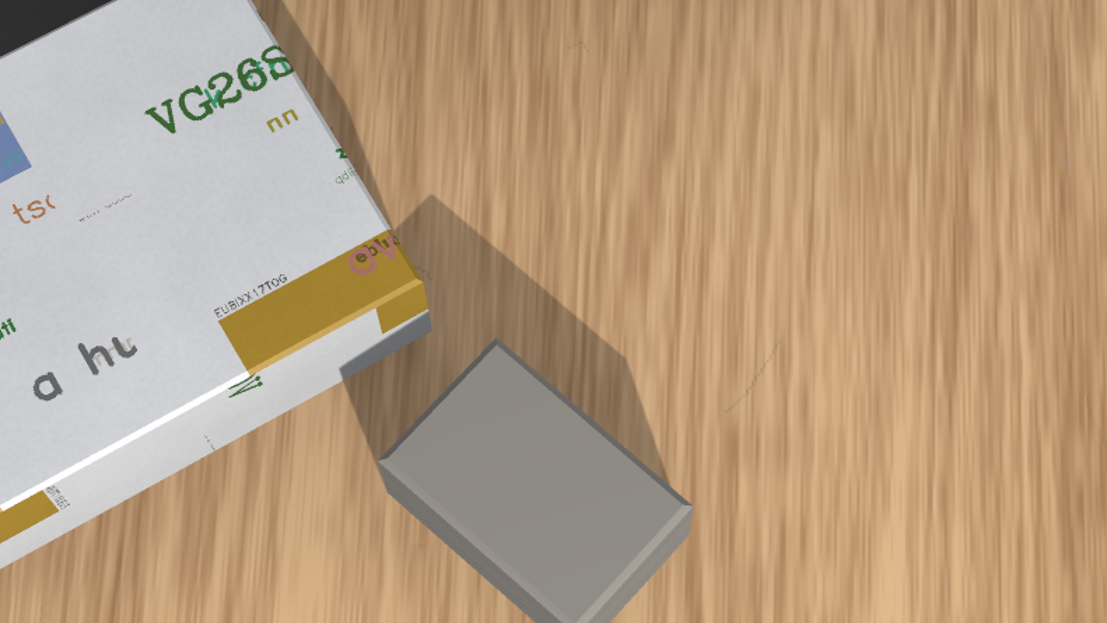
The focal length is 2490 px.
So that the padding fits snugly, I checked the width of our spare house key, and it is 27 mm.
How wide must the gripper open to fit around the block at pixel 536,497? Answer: about 30 mm
